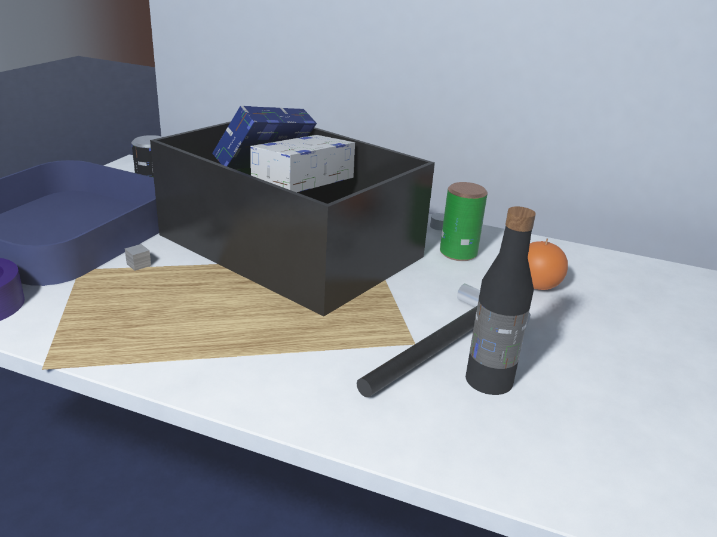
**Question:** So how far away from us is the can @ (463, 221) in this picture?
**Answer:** approximately 105.9 cm

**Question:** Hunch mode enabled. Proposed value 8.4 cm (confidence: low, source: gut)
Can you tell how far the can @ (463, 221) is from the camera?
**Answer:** approximately 105.9 cm

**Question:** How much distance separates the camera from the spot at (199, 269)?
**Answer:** approximately 101.7 cm

